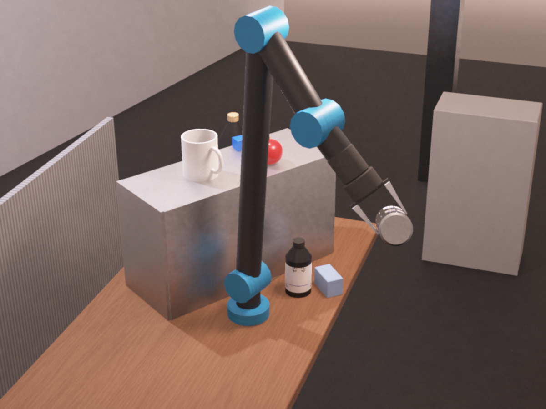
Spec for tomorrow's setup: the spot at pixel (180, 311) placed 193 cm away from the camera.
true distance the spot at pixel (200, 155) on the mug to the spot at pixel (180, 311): 37 cm
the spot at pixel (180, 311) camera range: 224 cm
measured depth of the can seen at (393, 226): 183 cm
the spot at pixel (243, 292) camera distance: 217 cm
